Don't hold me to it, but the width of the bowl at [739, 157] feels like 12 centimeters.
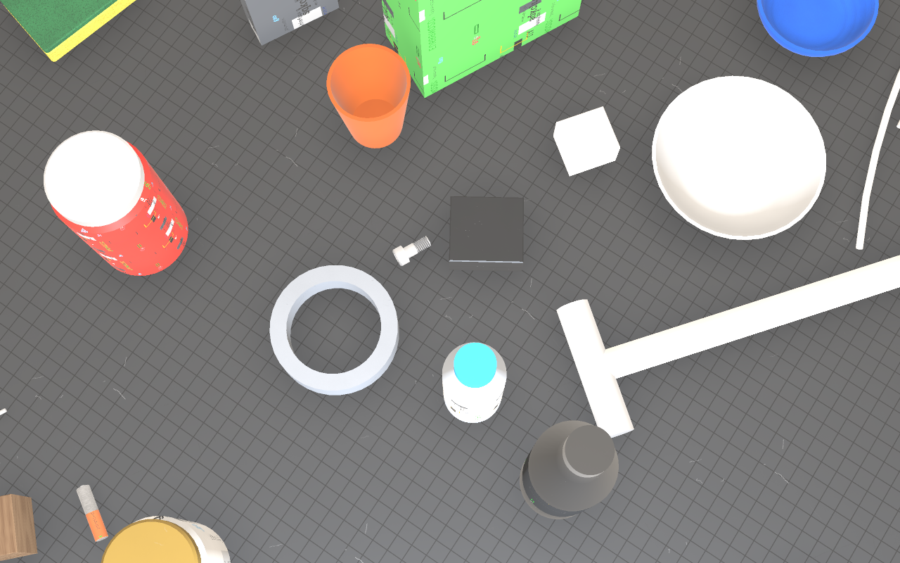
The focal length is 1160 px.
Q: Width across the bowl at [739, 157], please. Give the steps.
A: Distance from the camera ≈ 95.1 cm
Edges: (652, 157), (825, 157)
Size in the image = 825 - 652 = 173 px
Actual size = distance from the camera × size in the image / focal length = 95.1 × 173 / 1160 = 14.2 cm
